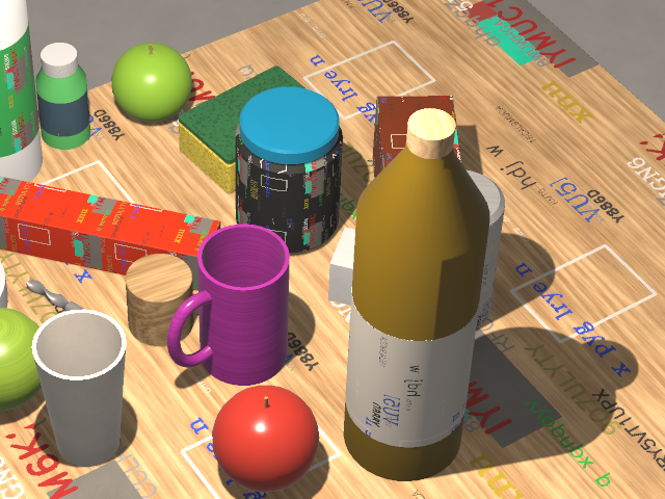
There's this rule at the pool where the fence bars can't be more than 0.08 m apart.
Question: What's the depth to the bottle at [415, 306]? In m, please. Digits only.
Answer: 1.25

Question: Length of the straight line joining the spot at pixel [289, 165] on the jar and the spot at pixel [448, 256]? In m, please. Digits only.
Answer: 0.28

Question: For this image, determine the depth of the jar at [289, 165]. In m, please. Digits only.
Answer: 1.47

